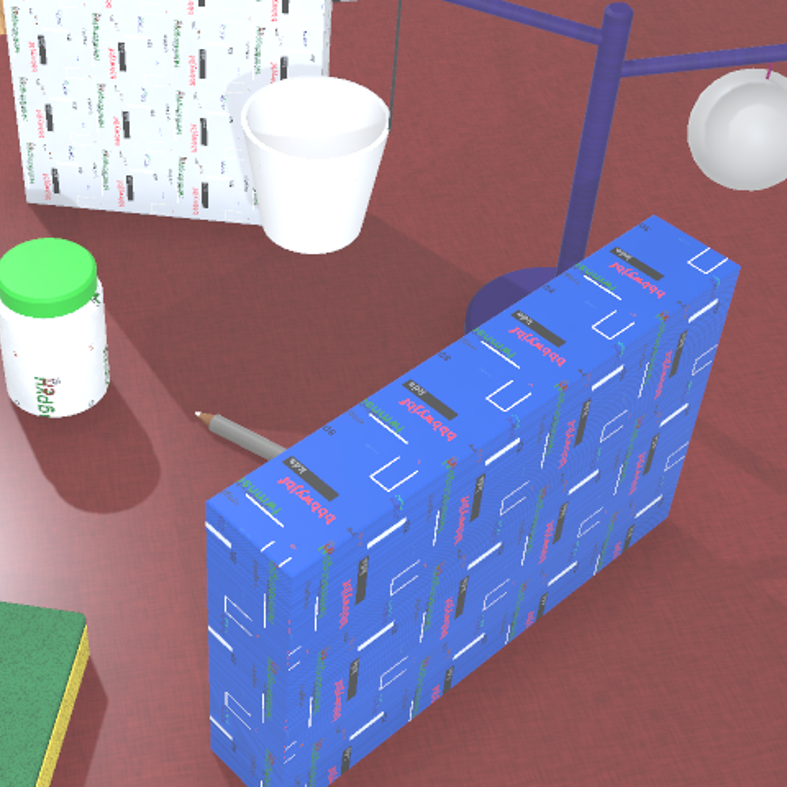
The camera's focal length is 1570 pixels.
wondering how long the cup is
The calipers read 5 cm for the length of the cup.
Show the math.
Real size = 5.0 cm, as given
There's nothing to calculate: the length is 5.0 cm.
